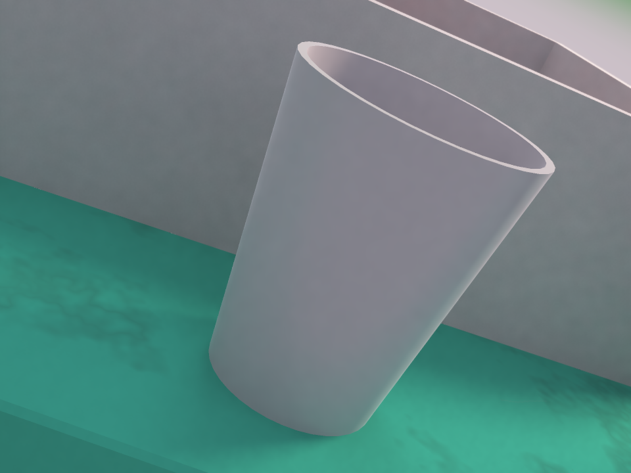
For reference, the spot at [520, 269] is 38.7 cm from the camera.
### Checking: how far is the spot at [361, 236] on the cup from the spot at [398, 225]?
Straight line: 1.1 cm.

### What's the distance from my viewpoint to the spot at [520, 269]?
Based on your figure, 38.7 cm.

